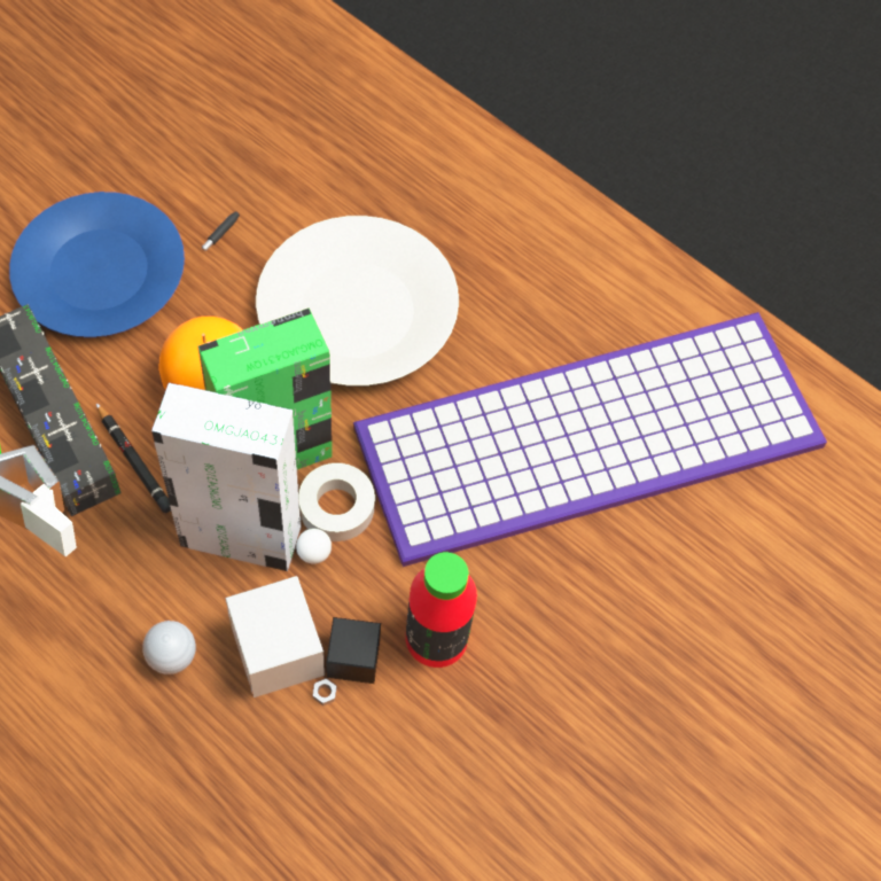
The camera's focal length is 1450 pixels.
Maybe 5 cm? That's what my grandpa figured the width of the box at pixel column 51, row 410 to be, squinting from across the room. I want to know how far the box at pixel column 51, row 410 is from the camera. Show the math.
Actual size ~ 4.5 cm
Endpoints: (24, 421), (75, 397)
Size in the image = sqrt((75 - 24)**2 + (421 - 397)**2) = 56 px
Distance from the camera = focal length * actual size / size in the image = 1450 * 4.5 / 56 = 116.5 cm
